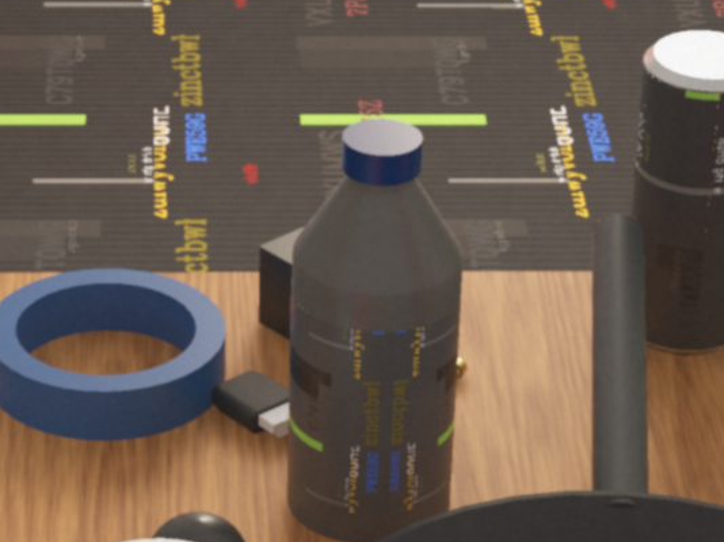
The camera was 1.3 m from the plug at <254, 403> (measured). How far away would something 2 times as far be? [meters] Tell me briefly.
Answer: That would be 2.6 m.
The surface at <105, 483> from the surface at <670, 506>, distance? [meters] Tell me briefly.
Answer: 0.23 m
